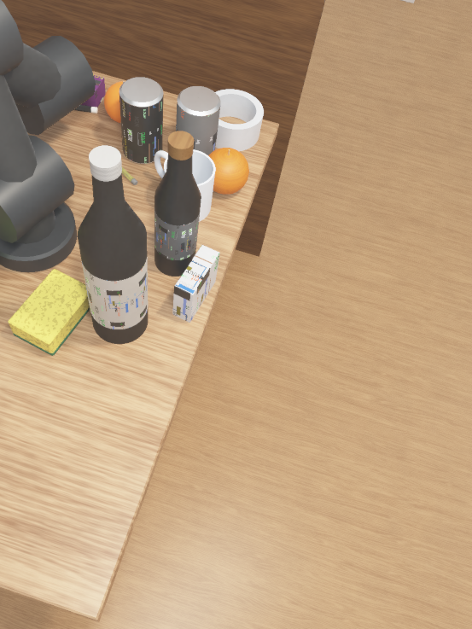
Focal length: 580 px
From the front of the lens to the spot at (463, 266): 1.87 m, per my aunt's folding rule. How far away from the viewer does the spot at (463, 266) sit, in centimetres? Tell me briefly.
Using the given value, 187 cm.

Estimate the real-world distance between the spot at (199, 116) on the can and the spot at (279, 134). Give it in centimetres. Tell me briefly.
Straight line: 57 cm.

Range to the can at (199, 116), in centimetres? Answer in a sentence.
That's 86.5 cm.

